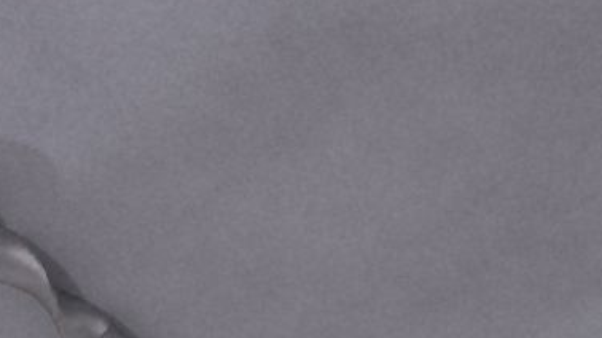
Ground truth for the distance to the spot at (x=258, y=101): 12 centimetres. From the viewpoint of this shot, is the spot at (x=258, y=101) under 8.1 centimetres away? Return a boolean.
false
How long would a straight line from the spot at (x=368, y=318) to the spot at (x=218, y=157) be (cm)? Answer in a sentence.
Taking depth into account, the spot at (x=368, y=318) and the spot at (x=218, y=157) are 3.5 centimetres apart.
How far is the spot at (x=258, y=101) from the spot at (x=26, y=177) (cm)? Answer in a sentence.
A string stretched from the spot at (x=258, y=101) to the spot at (x=26, y=177) would measure 3.2 centimetres.
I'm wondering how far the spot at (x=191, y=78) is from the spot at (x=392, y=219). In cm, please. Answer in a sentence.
The straight-line distance between the spot at (x=392, y=219) and the spot at (x=191, y=78) is 3.4 centimetres.
